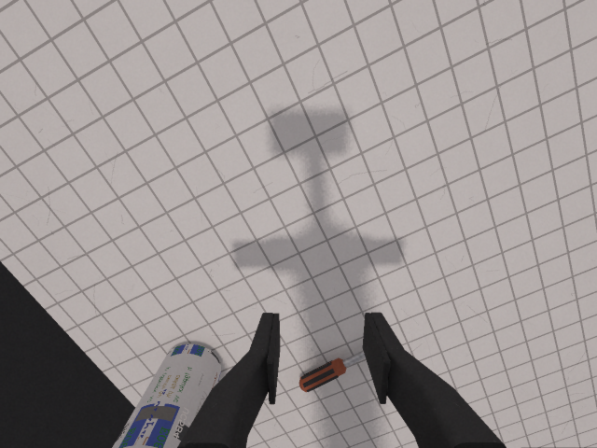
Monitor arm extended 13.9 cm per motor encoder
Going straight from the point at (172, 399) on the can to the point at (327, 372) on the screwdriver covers 13 cm.
